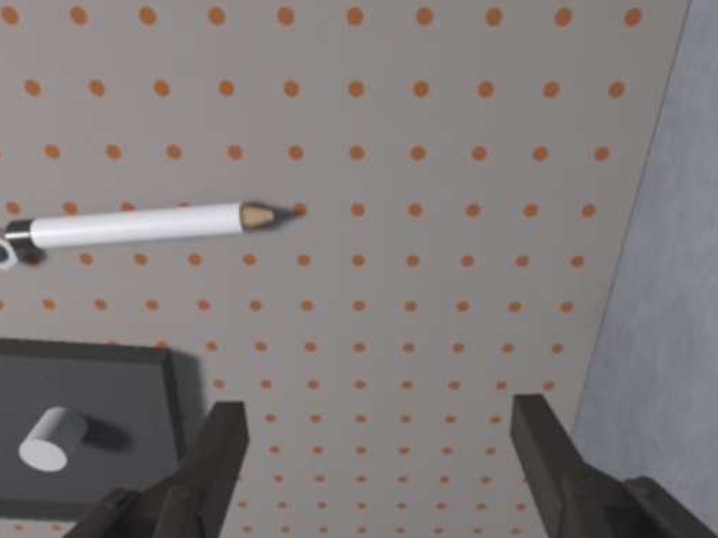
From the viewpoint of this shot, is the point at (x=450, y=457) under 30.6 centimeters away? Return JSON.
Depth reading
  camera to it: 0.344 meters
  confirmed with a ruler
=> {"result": false}
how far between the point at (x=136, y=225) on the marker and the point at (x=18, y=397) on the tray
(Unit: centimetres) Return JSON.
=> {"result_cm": 16.1}
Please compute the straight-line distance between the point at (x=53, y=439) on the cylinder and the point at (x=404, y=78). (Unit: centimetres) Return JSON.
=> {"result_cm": 28.1}
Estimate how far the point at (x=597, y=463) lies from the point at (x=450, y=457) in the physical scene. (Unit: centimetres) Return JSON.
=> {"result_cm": 40.1}
